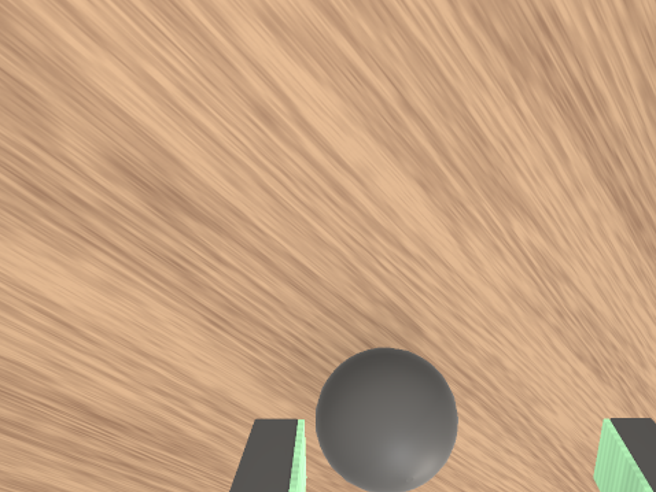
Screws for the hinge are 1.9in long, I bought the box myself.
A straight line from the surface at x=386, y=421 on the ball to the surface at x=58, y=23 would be 4.4in long.
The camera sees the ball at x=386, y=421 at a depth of 6.4in.
